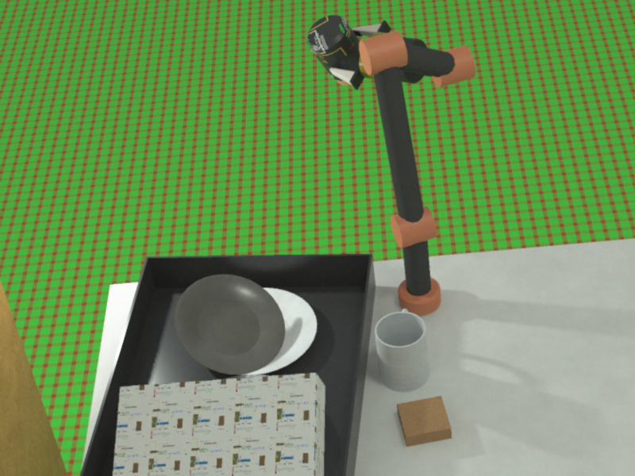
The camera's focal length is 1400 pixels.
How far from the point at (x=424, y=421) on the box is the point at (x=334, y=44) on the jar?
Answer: Somewhere around 0.7m.
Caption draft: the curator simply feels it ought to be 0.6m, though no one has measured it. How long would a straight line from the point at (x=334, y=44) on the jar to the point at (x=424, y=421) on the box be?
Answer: Roughly 0.7m in a straight line.
